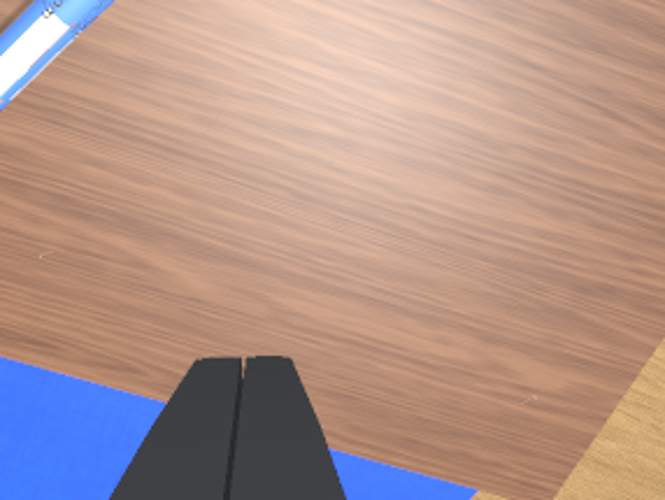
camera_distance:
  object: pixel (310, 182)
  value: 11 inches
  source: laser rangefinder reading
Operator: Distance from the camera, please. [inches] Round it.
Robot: 11 inches
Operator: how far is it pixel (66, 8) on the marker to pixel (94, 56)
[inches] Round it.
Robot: around 1 inch
